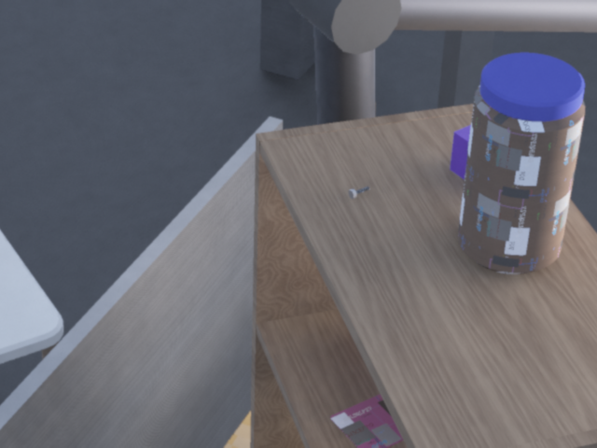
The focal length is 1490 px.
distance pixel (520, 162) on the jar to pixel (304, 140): 24.8 centimetres
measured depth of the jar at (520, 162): 101.6 centimetres
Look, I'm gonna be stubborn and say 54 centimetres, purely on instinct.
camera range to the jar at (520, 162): 101.6 centimetres
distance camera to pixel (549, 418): 95.9 centimetres
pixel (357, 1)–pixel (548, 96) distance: 27.9 centimetres
